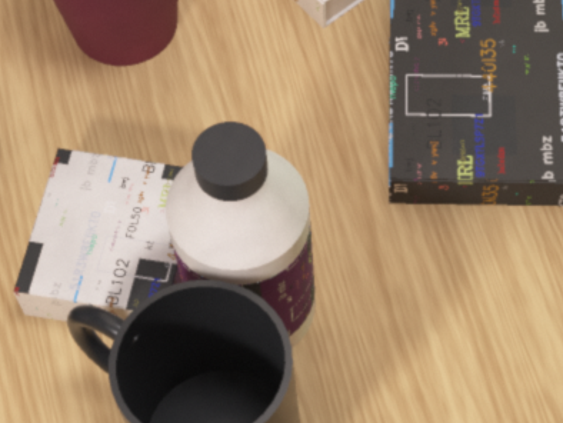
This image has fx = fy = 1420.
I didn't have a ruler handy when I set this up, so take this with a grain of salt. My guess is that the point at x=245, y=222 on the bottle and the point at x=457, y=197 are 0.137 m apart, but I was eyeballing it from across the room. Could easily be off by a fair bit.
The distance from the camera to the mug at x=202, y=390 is 0.669 m.
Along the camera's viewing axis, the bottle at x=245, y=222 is 0.583 m out.
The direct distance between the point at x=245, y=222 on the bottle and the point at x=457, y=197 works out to 0.164 m.
